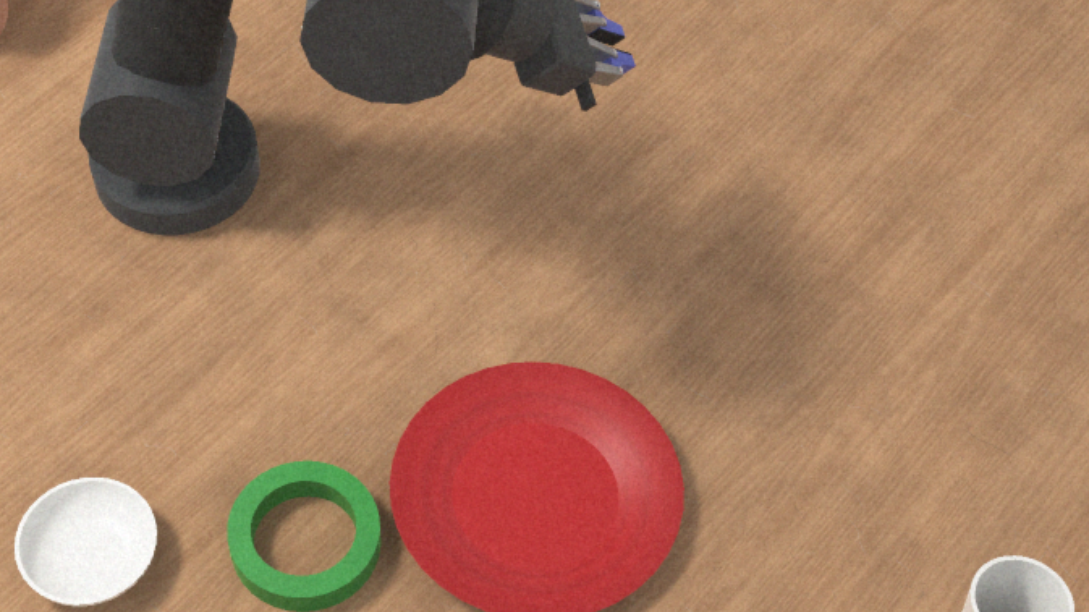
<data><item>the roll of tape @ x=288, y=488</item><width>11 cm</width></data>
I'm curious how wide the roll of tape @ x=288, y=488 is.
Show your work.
Actual size ~ 11.0 cm (your figure)
Answer: 11.0 cm
